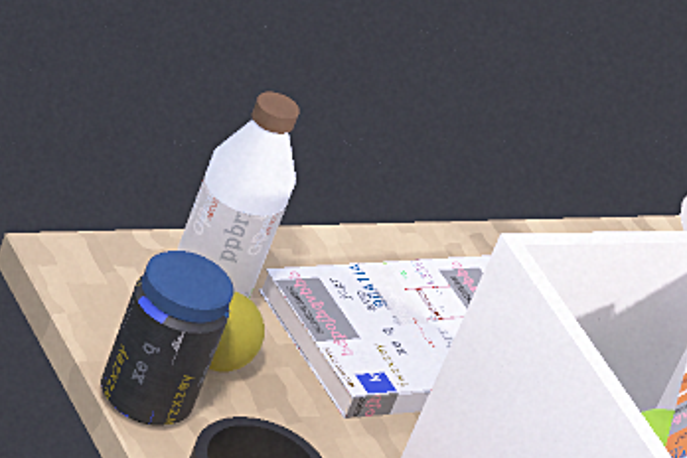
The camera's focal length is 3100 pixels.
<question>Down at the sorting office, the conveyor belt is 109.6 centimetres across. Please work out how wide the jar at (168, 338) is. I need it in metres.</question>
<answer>Around 0.06 m.</answer>
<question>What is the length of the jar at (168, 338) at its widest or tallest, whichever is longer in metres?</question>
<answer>Around 0.12 m.</answer>
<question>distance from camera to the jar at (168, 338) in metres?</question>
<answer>Around 2.03 m.</answer>
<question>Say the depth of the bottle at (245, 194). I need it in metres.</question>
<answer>Around 2.11 m.</answer>
